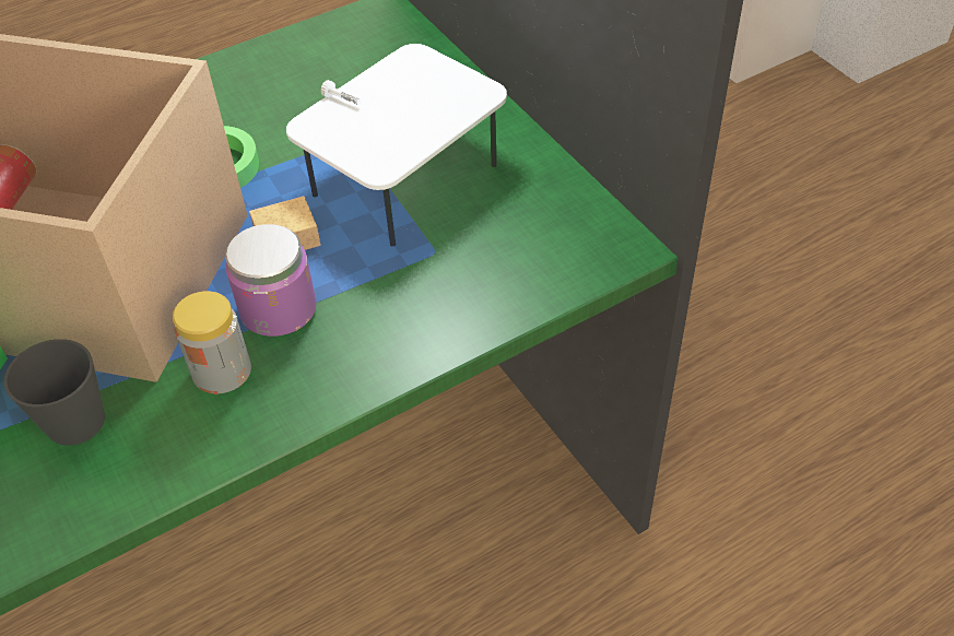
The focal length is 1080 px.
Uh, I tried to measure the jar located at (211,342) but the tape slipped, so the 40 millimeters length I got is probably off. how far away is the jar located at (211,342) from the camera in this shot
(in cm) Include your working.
Physical size ~ 10.8 cm
Edges: (195, 293), (227, 391)
Apparent size = sqrt((227 - 195)**2 + (391 - 293)**2) = 103 px
Depth = focal length * physical size / apparent size = 1080 * 10.8 / 103 = 113.2 cm
